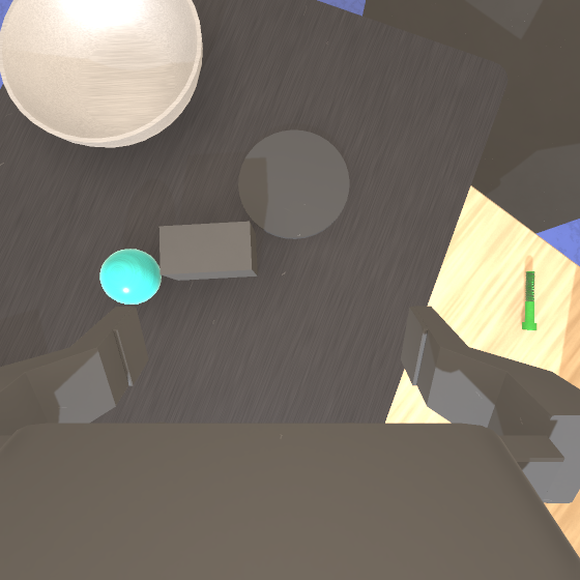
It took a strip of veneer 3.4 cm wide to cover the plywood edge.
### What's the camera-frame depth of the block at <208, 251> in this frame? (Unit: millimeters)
228

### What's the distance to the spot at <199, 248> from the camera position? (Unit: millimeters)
228

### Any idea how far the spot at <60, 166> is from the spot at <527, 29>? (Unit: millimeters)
604

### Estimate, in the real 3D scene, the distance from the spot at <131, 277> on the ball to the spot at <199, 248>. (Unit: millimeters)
49

